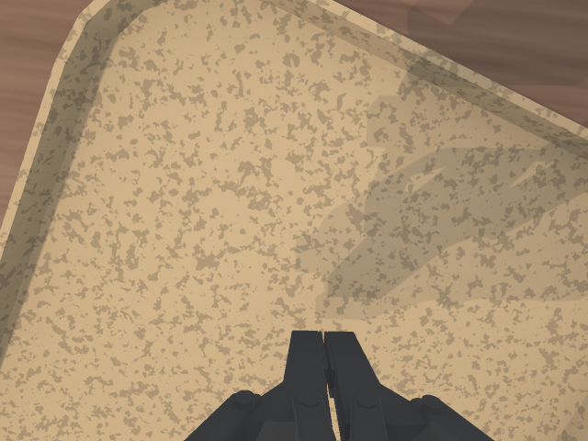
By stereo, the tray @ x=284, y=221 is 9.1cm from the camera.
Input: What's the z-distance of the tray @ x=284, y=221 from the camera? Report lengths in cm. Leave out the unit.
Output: 9.1
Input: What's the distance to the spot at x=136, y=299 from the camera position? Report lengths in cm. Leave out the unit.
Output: 9.5
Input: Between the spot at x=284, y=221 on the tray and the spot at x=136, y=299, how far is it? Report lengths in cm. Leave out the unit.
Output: 5.1
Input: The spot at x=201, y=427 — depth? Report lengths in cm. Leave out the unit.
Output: 4.7
